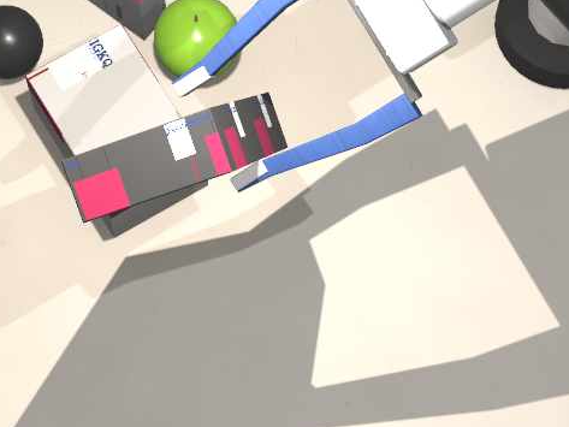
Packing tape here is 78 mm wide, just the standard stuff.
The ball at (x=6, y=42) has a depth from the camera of 1430 mm.
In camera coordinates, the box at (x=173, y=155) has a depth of 1063 mm.
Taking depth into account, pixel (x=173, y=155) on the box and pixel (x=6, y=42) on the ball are 408 mm apart.
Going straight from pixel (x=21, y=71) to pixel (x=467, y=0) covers 471 mm.
